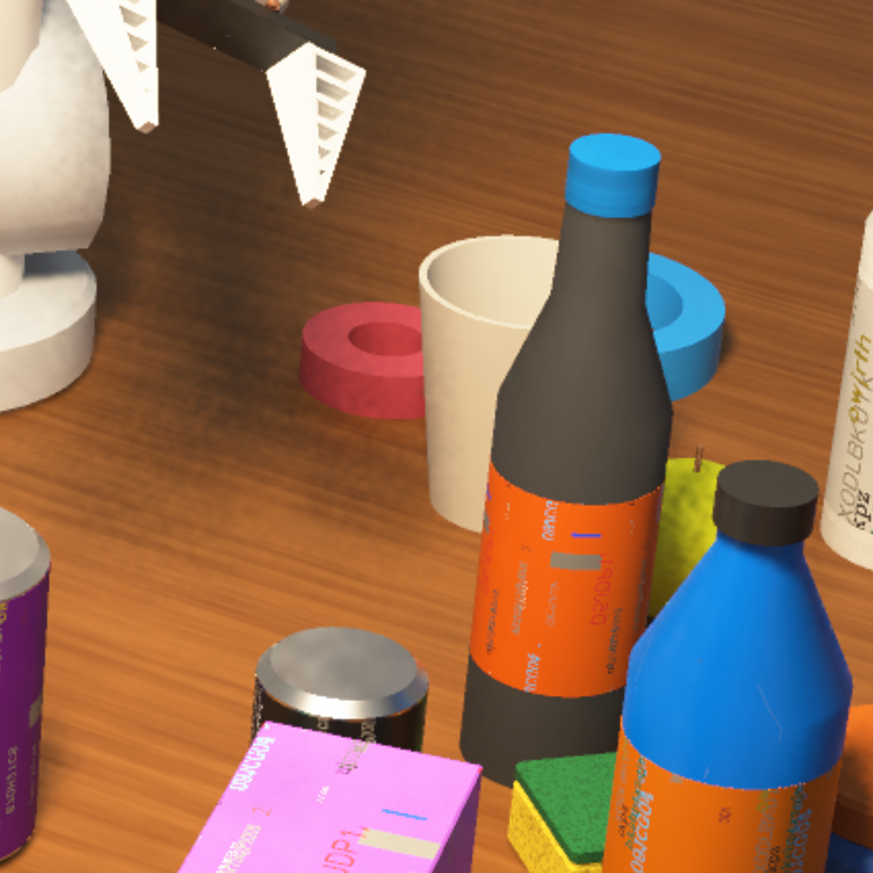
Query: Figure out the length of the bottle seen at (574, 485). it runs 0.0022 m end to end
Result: Roughly 0.22 m. The 0.0022 m figure must have the wrong number or unit.
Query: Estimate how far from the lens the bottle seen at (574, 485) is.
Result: around 1.54 m
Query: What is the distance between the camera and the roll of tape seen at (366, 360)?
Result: around 1.85 m
